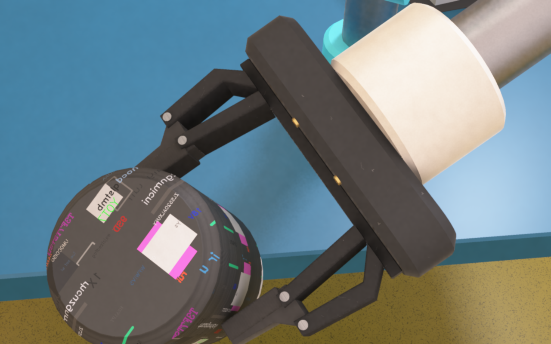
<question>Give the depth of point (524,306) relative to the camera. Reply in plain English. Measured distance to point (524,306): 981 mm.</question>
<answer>Seen from the camera, point (524,306) lies at a depth of 981 mm.</answer>
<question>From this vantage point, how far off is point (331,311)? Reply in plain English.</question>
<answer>Point (331,311) sits 230 mm from the camera.</answer>
